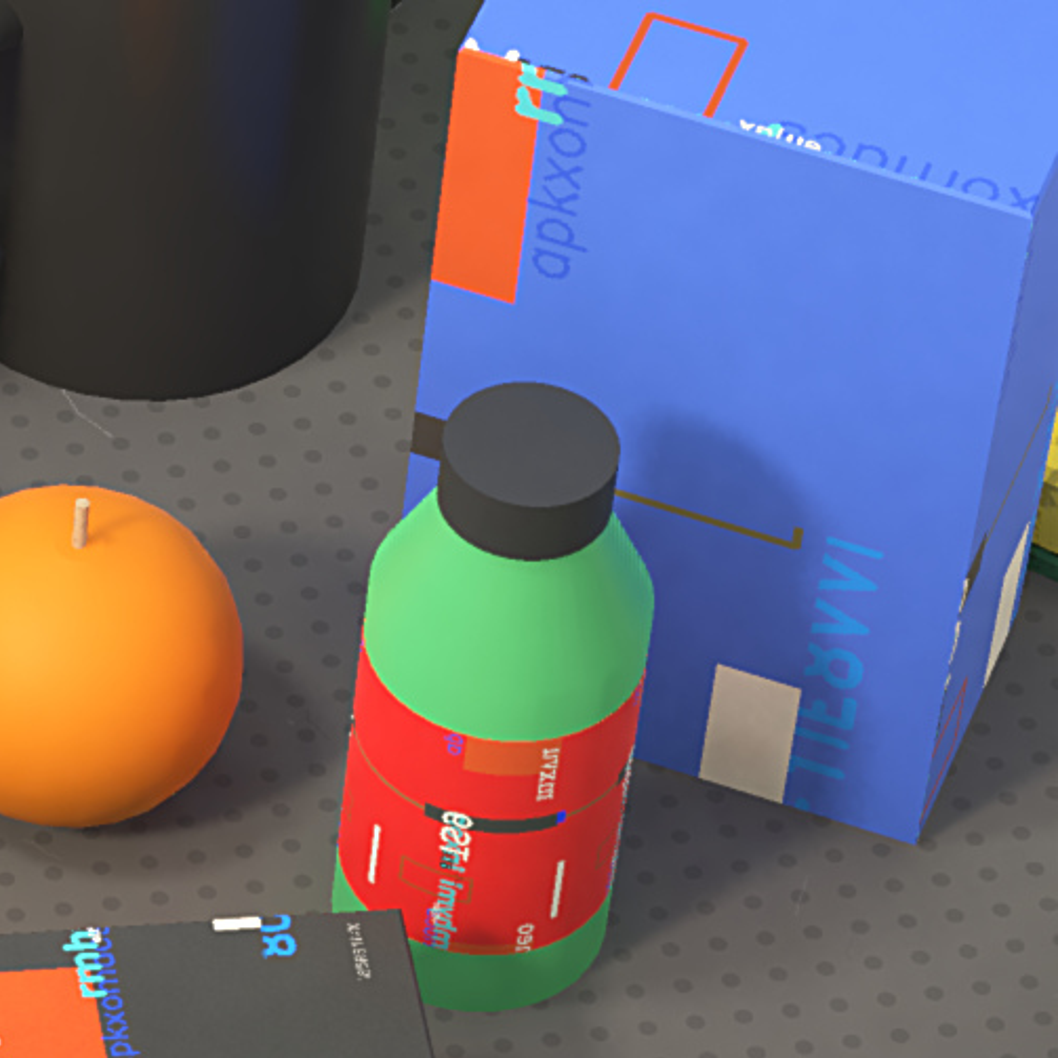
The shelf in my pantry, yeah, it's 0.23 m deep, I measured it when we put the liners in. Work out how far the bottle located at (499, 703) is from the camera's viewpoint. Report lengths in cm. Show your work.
Physical size ≈ 4.8 cm
Opposite edges: (358, 677), (637, 715)
Size in pixels = √((637 - 358)² + (715 - 677)²) = 282 px
Focal length ≈ 8850 px
Depth = focal length · physical size / size in pixels = 8850 · 4.8 / 282 = 150.6 cm
